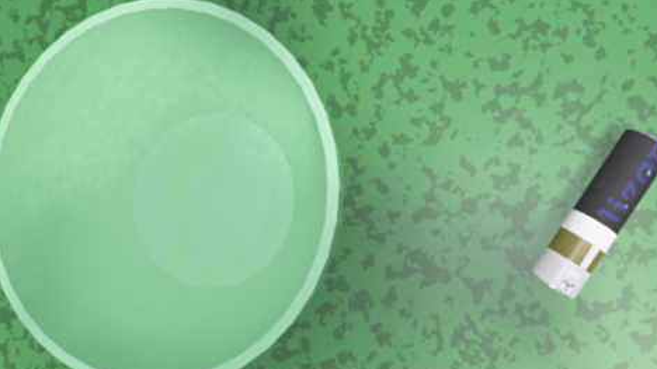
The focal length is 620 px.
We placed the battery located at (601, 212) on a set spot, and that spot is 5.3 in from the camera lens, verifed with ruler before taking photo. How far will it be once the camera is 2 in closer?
That comes to 3.3 in.
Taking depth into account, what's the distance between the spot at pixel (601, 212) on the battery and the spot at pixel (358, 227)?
2.4 in
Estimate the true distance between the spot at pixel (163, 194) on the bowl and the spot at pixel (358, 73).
2.5 in
